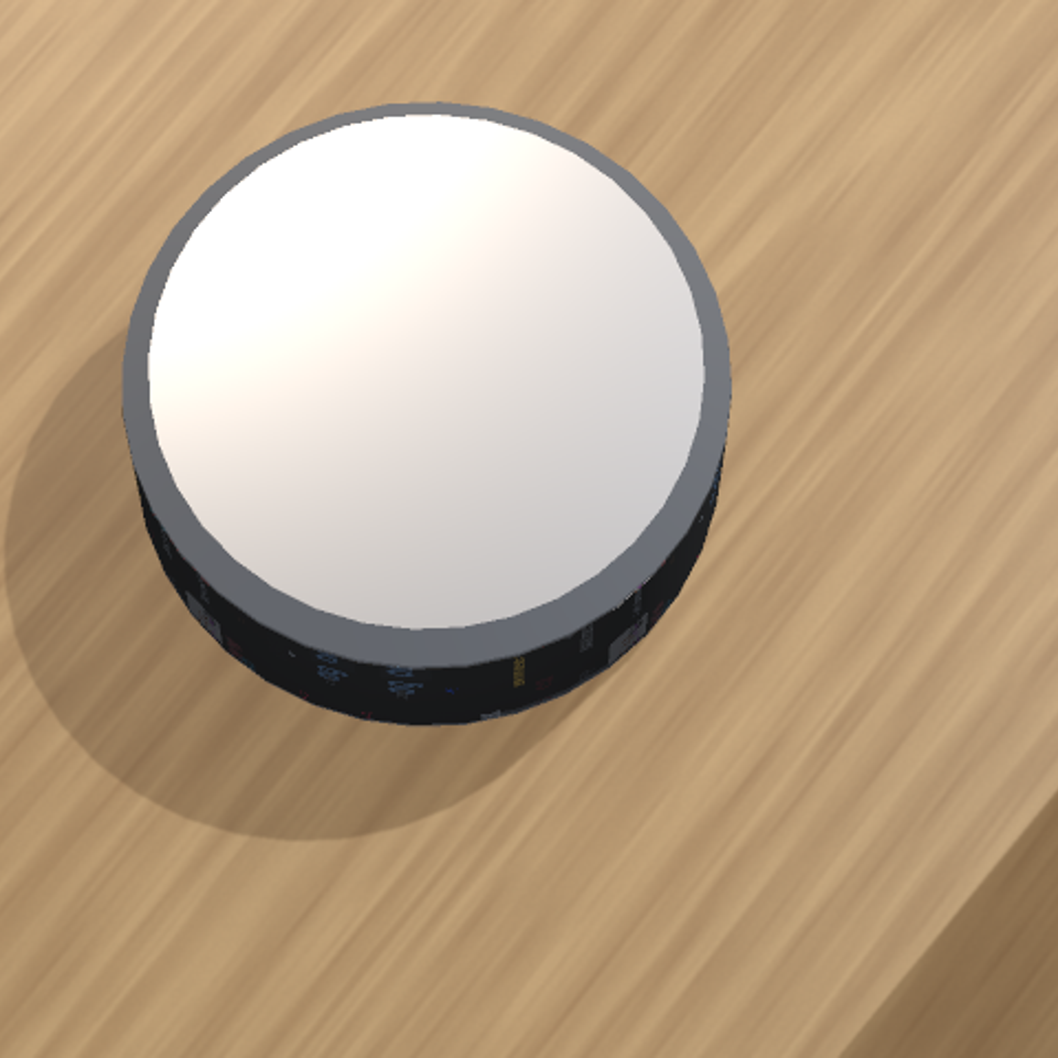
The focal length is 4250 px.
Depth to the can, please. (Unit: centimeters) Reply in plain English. I'd estimate 58.5 cm.
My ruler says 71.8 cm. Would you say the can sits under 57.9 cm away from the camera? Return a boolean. false
